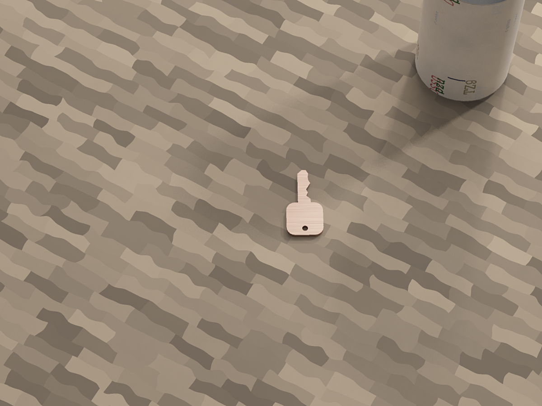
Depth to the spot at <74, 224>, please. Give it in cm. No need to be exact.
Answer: 107 centimetres
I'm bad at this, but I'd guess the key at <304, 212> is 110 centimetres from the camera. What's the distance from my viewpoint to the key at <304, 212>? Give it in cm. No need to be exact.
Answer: 107 centimetres
